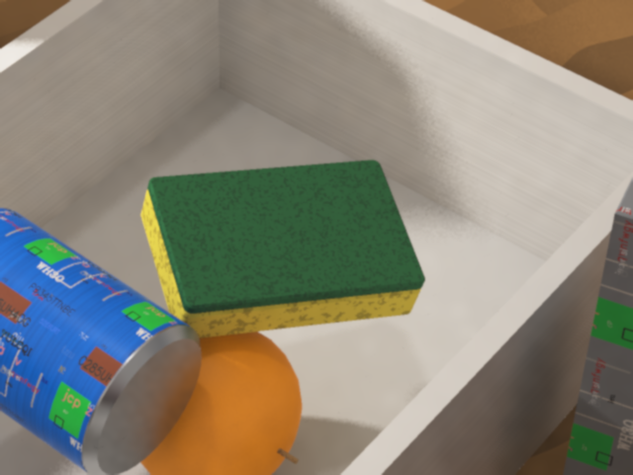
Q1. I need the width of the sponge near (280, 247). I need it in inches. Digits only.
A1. 3.1

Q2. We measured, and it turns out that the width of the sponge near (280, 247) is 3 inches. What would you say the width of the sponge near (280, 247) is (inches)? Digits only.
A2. 3

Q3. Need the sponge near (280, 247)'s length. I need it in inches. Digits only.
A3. 4.5

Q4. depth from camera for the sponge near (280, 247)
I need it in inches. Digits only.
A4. 31.7

